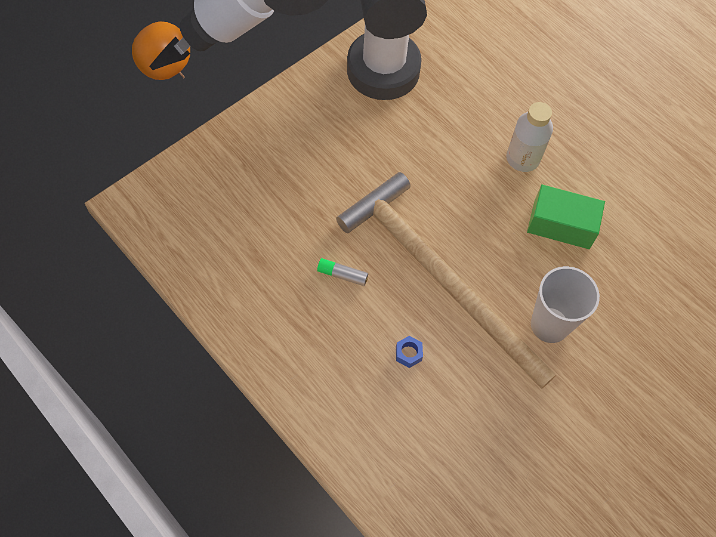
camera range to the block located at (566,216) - 112.8 cm
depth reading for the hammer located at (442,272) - 111.2 cm
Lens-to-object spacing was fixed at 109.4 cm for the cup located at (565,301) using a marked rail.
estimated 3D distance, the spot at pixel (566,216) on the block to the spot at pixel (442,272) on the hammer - 18 cm
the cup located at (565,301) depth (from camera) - 109.4 cm
